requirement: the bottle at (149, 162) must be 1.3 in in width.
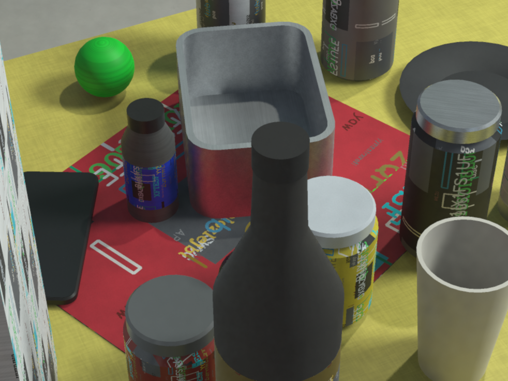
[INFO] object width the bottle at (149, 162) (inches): 1.7
